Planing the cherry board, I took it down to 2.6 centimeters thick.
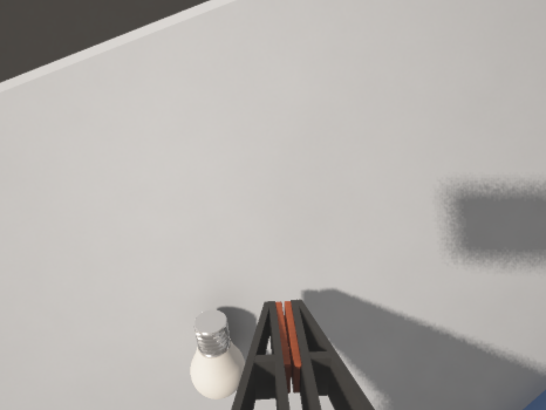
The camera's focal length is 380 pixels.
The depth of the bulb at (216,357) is 13.3 centimeters.
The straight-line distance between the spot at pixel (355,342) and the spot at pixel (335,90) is 10.6 centimeters.
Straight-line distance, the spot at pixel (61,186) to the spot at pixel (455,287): 14.6 centimeters.
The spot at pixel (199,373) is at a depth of 13.6 centimeters.
